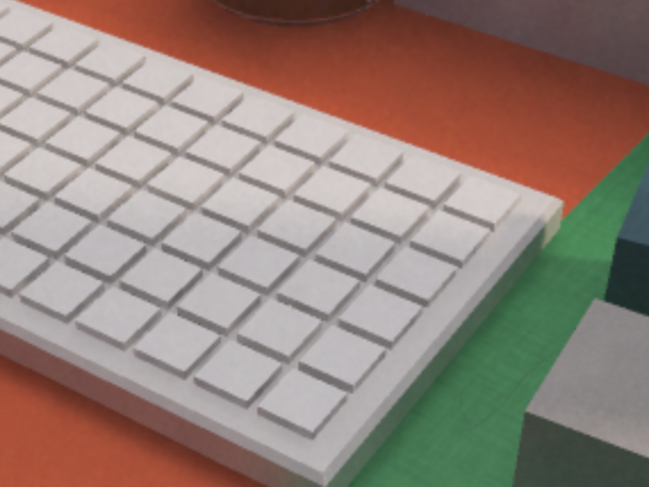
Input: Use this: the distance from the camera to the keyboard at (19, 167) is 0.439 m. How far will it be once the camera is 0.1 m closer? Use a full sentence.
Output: It works out to 0.339 m.
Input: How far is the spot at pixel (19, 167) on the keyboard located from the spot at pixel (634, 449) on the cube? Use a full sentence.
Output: The direct distance between the spot at pixel (19, 167) on the keyboard and the spot at pixel (634, 449) on the cube works out to 0.205 m.
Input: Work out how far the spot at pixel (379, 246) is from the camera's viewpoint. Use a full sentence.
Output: The distance from the camera to the spot at pixel (379, 246) is 0.414 m.
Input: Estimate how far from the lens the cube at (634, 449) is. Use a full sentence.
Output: Along the camera's viewing axis, the cube at (634, 449) is 0.324 m out.
